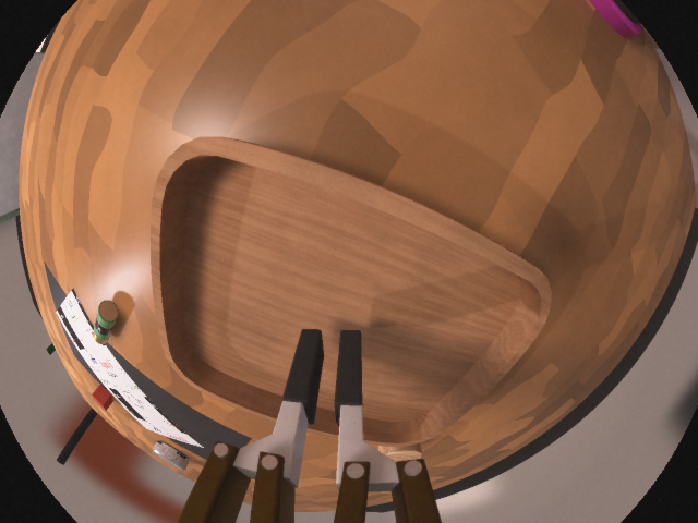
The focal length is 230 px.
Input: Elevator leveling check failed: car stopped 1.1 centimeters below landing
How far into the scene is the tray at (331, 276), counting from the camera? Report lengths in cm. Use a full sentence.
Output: The tray at (331, 276) has a depth from the camera of 10.7 centimeters.
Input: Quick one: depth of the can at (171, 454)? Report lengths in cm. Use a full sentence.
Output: The camera is separated from the can at (171, 454) by 26.2 centimeters.
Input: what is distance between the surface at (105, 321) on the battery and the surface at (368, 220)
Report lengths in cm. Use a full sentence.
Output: Going straight from the surface at (105, 321) on the battery to the surface at (368, 220) covers 22.5 centimeters.
